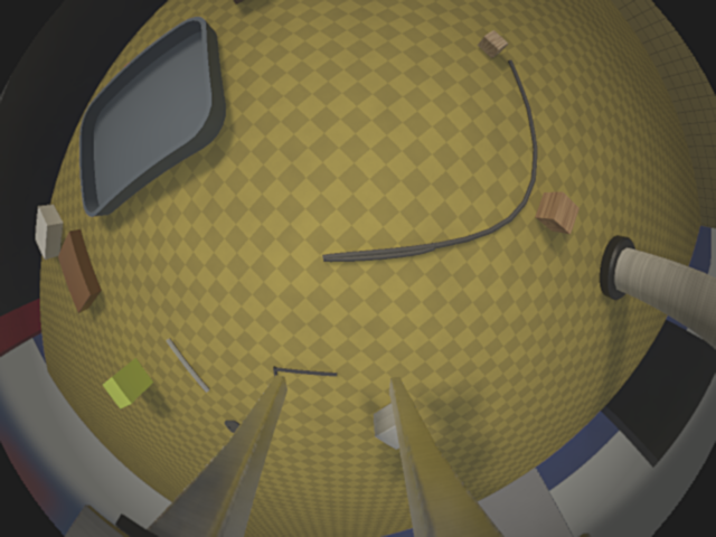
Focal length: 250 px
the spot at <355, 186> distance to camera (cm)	20
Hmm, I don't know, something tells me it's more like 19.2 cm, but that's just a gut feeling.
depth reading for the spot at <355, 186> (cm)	20
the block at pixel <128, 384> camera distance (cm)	21.1
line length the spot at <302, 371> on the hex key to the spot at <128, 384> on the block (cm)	27.2
